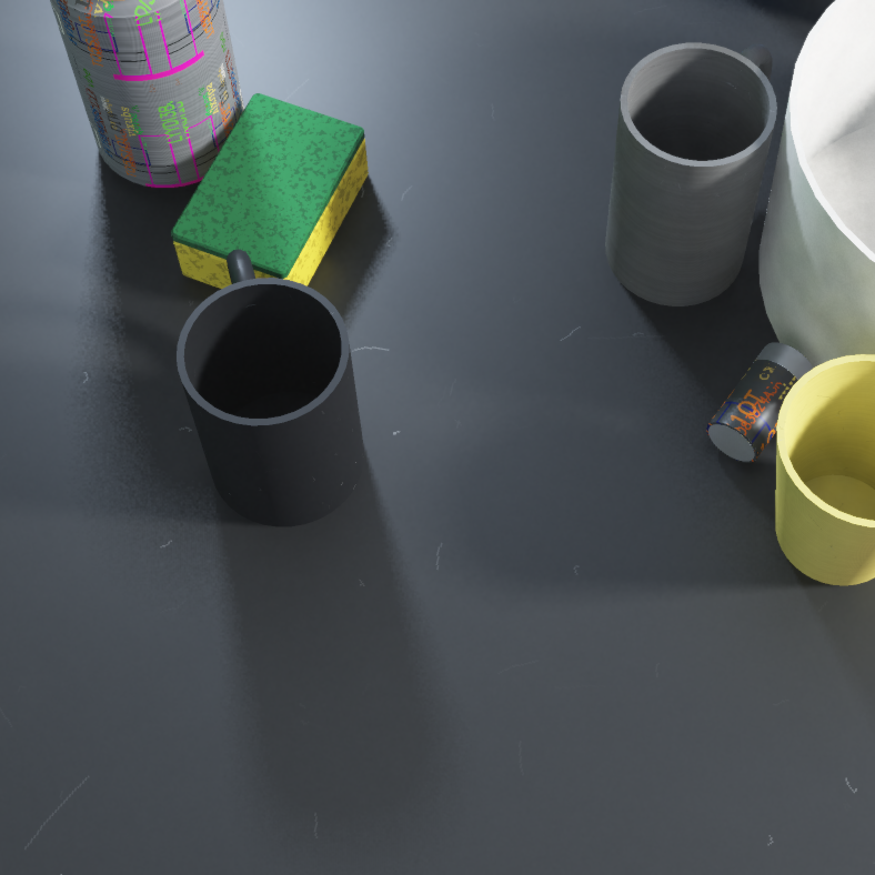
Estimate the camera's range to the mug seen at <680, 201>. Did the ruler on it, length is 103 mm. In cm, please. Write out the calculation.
True size = 10.3 cm, as given
Opposite edges: (677, 305), (704, 43)
Size in the image = sqrt((704 - 677)^2 + (305 - 43)^2) = 263 px
Focal length: about 1720 px
Depth = focal length * true size / size in the image = 1720 * 10.3 / 263 = 67.4 cm
